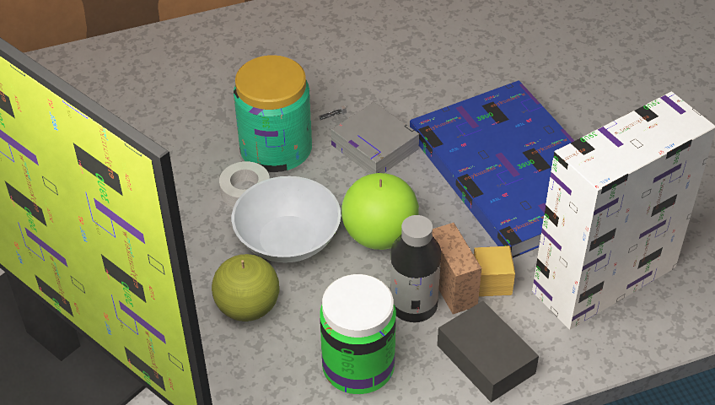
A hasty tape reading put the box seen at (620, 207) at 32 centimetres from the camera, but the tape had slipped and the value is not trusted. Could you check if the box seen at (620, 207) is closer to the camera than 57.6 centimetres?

Nope

